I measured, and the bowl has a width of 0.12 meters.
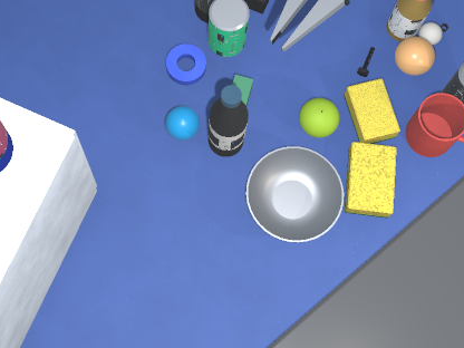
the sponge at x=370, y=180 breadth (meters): 0.06
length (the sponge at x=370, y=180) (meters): 0.09
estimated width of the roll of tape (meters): 0.05
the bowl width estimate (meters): 0.12
